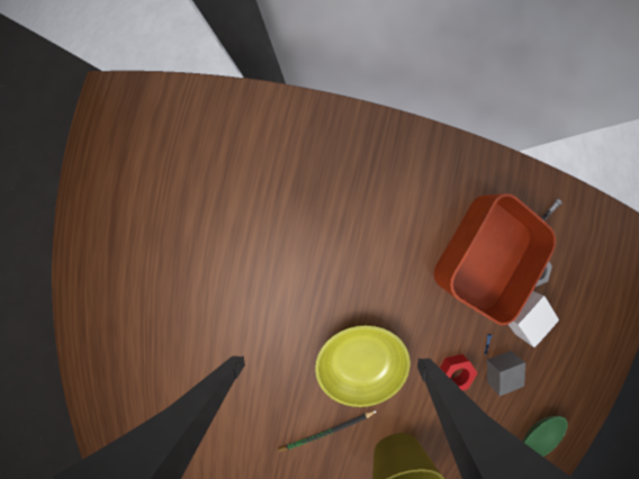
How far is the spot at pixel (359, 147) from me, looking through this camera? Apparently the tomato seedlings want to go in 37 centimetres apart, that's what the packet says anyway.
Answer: ~29.8 centimetres
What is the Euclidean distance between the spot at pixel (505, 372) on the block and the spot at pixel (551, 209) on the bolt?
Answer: ~19.7 centimetres
